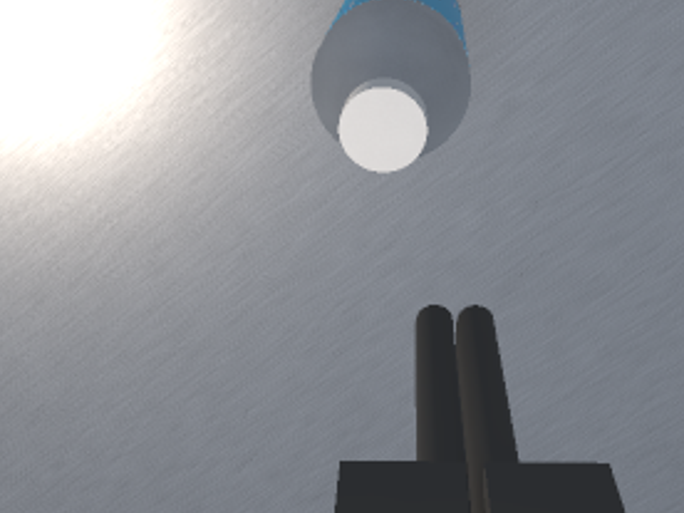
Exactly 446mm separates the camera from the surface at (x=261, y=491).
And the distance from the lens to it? 446mm
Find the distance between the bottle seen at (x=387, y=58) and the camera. 231mm
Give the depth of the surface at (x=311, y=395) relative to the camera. 420mm
